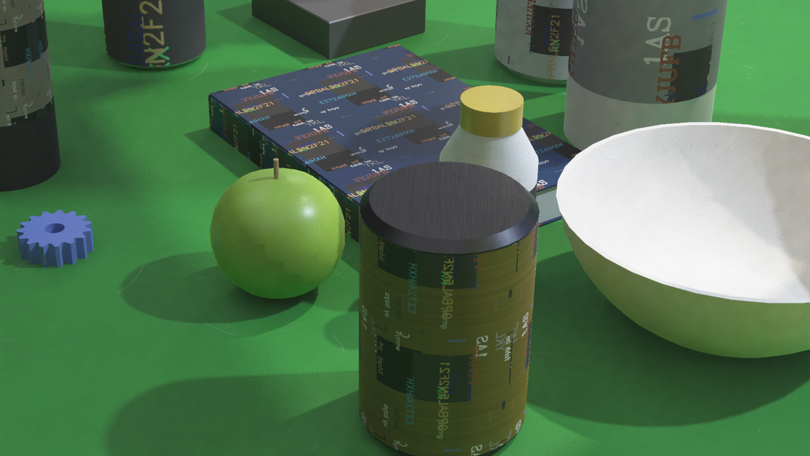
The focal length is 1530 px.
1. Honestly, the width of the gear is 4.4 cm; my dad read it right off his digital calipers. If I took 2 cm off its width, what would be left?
2.4 cm
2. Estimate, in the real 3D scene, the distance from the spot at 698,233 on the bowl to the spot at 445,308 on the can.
~27.9 cm
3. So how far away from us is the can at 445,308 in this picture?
~71.4 cm
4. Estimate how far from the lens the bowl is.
~93.9 cm
